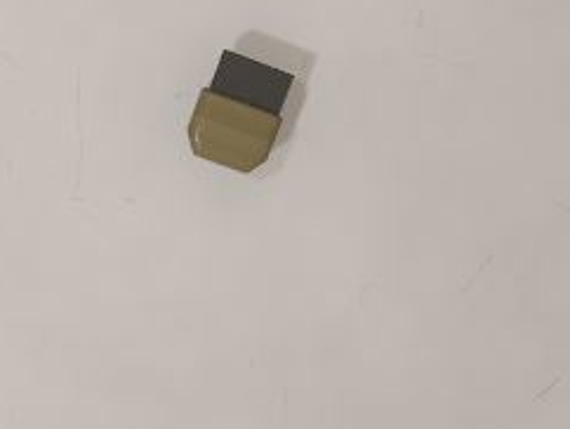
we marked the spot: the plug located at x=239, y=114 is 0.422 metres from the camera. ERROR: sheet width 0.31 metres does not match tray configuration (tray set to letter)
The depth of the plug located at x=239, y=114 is 0.422 metres.
